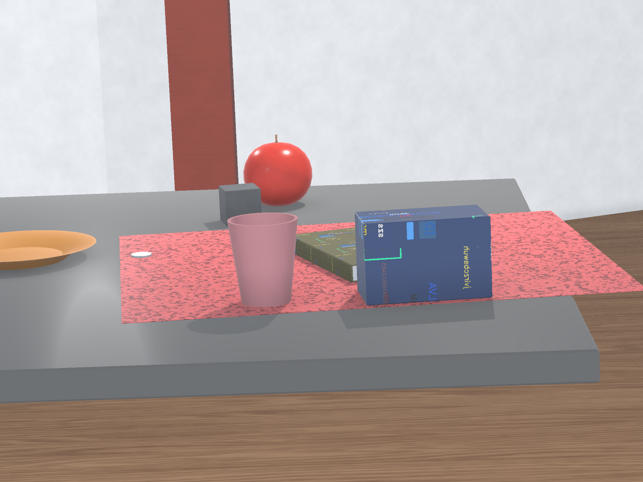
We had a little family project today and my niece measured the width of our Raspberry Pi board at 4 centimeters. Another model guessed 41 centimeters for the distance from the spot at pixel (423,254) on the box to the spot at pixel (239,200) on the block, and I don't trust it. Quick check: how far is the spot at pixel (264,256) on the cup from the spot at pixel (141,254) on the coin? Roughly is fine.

31 centimeters

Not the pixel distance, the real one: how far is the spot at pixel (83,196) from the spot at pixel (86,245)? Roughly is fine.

39 centimeters

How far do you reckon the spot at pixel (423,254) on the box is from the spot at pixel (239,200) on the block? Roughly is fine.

46 centimeters

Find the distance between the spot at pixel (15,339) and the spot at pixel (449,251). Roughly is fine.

41 centimeters

